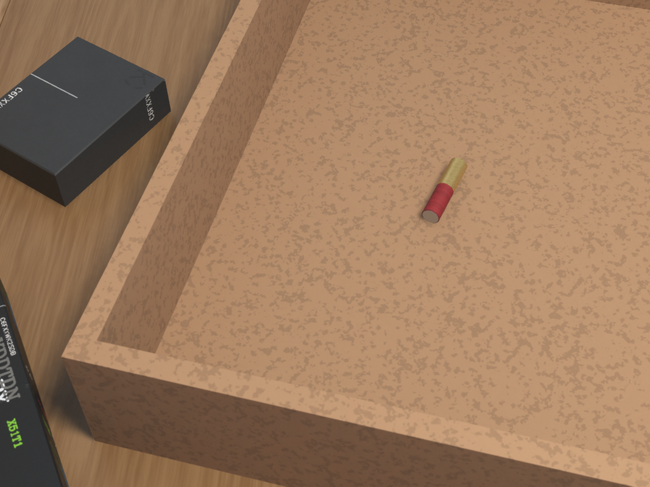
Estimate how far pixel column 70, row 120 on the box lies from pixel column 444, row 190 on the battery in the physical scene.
219 millimeters
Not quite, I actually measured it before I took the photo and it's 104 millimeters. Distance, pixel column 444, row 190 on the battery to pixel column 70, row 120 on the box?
104 millimeters
